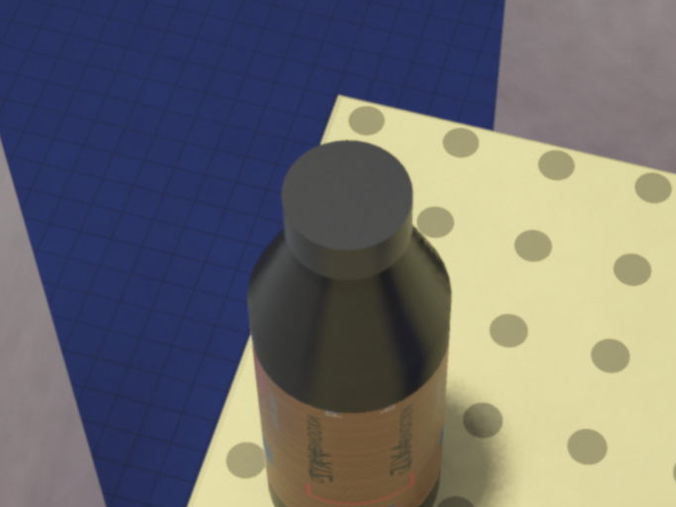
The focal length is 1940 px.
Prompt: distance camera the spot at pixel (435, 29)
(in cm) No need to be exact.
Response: 181

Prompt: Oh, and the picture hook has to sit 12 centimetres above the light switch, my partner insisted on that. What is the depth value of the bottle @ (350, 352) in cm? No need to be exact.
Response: 46

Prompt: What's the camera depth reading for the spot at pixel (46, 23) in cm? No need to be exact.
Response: 182

